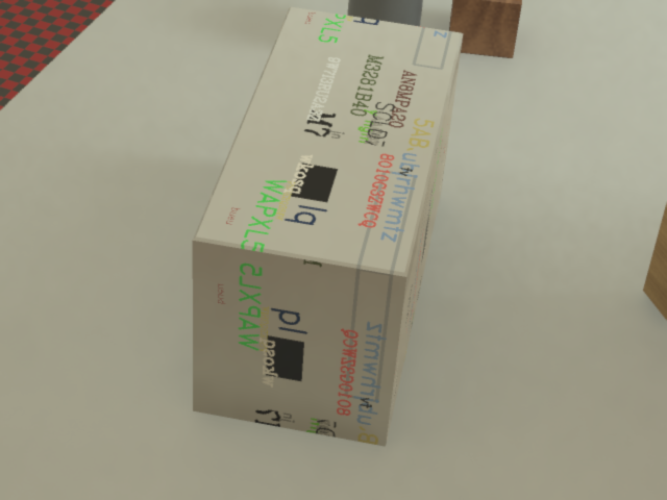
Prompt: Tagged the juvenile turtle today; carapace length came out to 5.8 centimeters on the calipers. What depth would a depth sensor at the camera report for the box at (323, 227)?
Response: ~41.4 centimeters

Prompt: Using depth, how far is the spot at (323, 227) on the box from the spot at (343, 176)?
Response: ~2.5 centimeters

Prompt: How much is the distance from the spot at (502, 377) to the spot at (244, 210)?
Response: ~11.2 centimeters

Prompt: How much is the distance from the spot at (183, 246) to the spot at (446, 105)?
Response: ~11.1 centimeters

